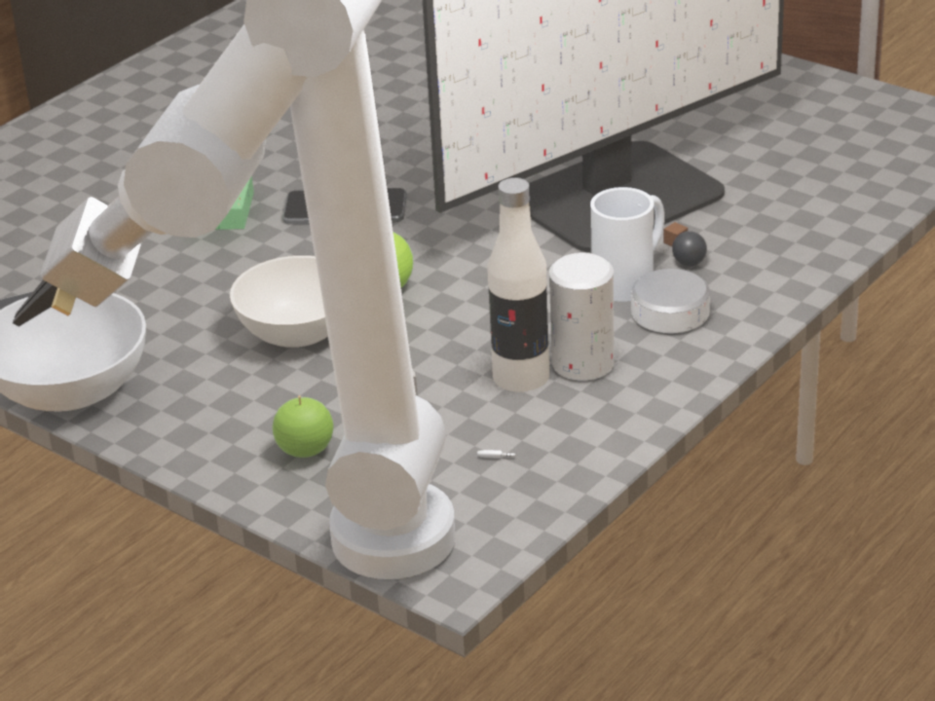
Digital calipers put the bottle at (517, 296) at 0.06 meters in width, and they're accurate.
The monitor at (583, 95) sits 2.47 meters from the camera.
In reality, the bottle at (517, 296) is 0.06 meters wide.
